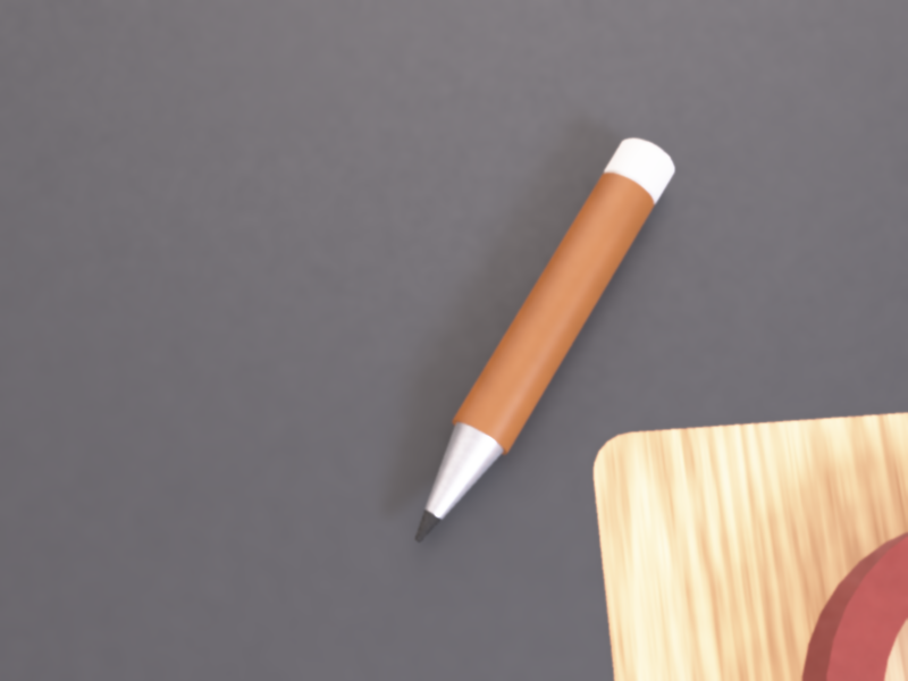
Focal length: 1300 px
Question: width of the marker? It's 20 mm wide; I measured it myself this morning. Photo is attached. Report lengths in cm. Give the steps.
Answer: True size = 2.0 cm, as given
So the width is 2.0 cm.
